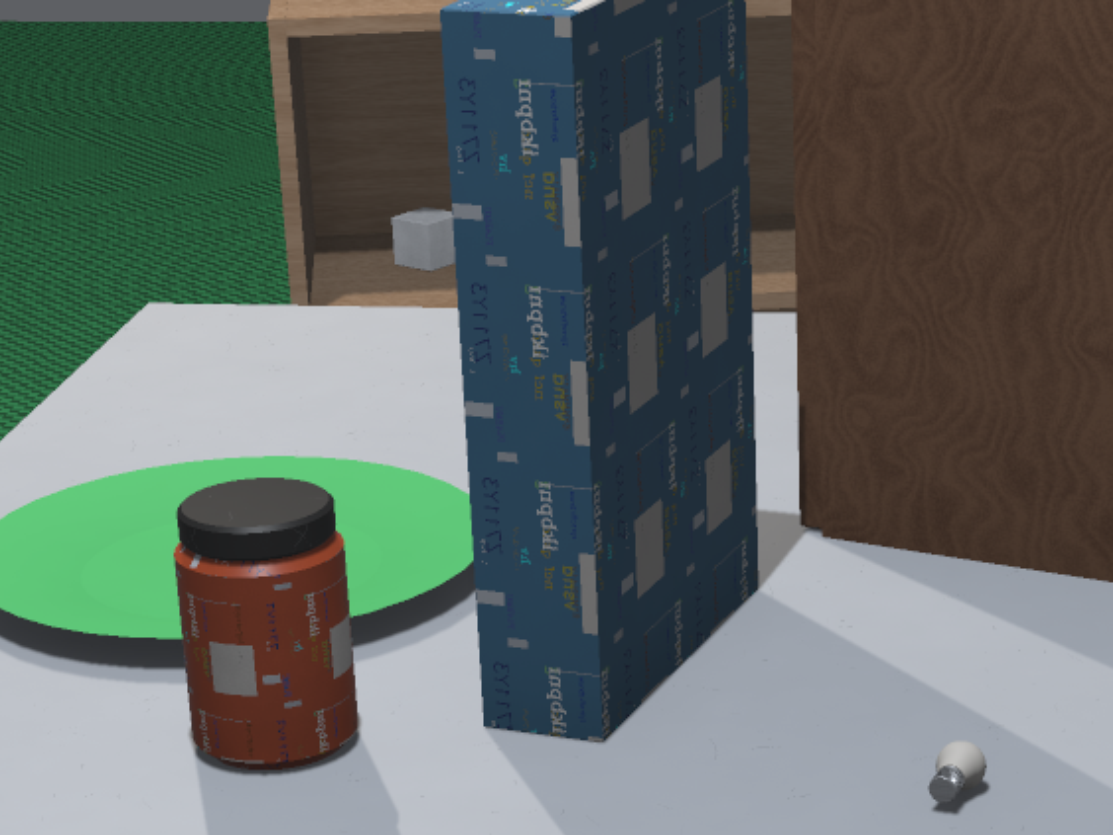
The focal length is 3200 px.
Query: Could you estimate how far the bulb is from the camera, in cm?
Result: Approximately 129 centimetres.
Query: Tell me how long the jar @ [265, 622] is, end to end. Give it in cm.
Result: Approximately 12 centimetres.
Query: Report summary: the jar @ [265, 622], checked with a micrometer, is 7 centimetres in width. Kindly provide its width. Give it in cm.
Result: 7 centimetres.
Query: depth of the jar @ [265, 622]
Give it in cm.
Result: Approximately 135 centimetres.
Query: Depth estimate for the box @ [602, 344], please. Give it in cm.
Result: Approximately 134 centimetres.
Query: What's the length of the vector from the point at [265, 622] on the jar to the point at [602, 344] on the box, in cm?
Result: Approximately 18 centimetres.
